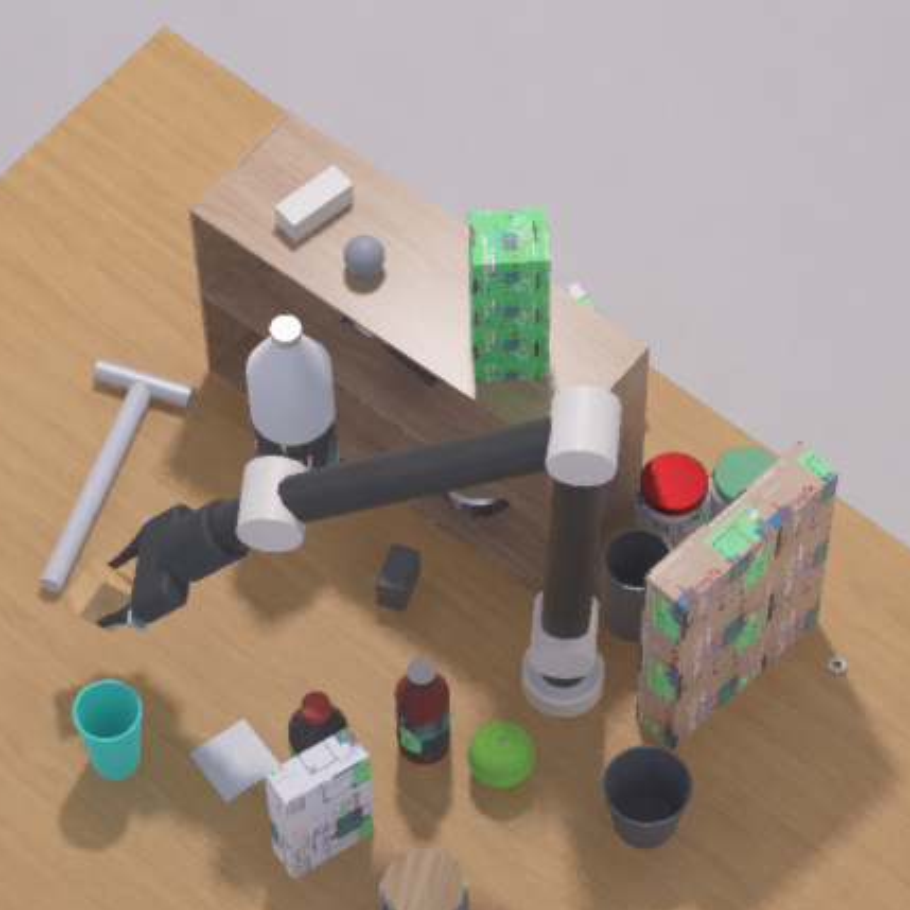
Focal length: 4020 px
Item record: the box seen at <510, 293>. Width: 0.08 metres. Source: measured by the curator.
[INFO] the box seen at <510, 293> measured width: 0.08 metres.
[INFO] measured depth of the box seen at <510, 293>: 3.96 metres.
